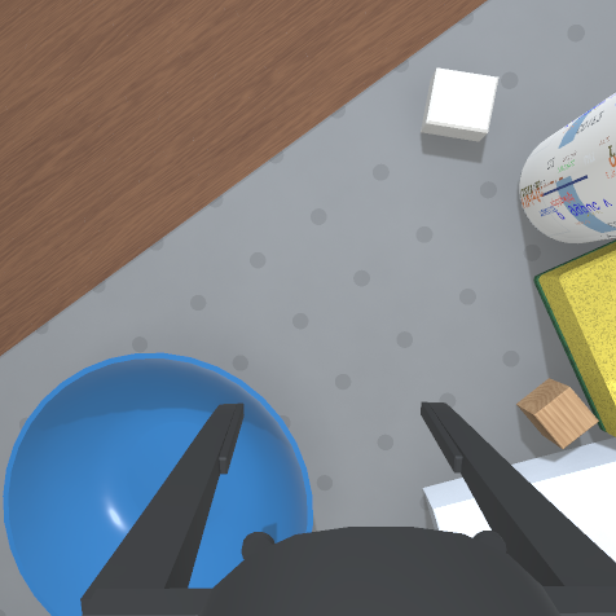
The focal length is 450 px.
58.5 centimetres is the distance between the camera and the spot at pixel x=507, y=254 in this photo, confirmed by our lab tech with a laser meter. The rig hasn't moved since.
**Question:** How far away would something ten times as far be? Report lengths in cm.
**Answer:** 585 centimetres

